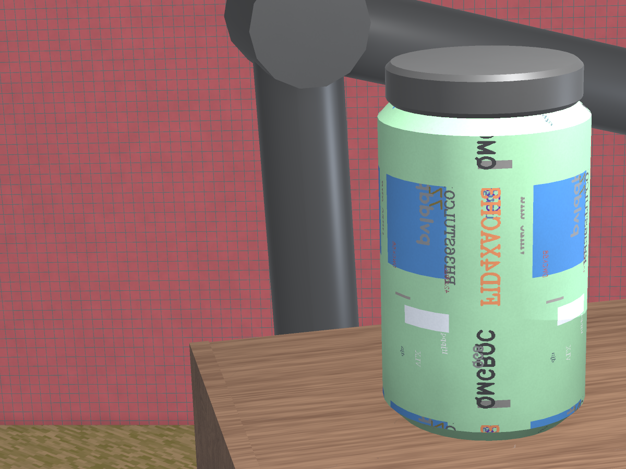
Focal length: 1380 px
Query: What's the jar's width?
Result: 3 inches
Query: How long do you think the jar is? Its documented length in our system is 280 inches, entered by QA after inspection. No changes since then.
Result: About 5.8 inches, going by the photo. Is 280 inches a typo?
